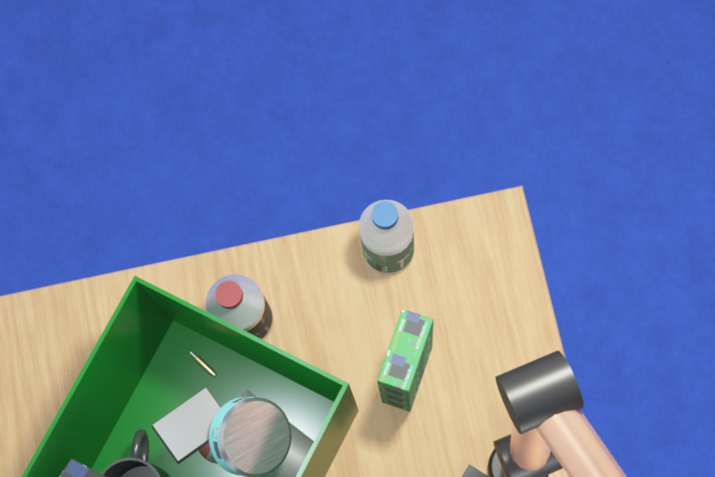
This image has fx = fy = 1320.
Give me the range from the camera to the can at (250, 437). The scene depth at the can at (250, 437) is 1.4 metres.
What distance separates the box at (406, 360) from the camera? The camera sees the box at (406, 360) at a depth of 1.43 metres.
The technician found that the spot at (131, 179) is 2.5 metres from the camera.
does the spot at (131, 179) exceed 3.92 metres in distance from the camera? No.
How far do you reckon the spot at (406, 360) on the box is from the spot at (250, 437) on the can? In the real scene, the spot at (406, 360) on the box and the spot at (250, 437) on the can are separated by 0.18 metres, point to point.
